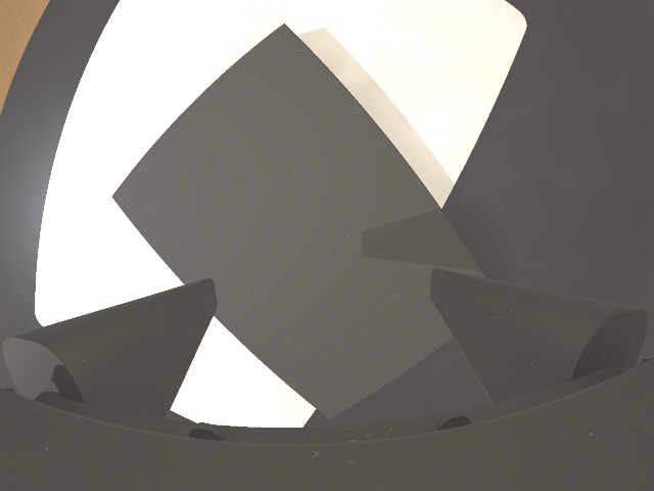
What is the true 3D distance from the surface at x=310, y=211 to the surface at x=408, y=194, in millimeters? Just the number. 59
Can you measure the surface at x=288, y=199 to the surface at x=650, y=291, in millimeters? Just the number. 419
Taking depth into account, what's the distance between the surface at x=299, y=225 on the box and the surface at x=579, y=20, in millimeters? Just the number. 307
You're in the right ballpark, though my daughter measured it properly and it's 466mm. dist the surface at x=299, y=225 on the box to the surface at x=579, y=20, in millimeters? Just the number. 466
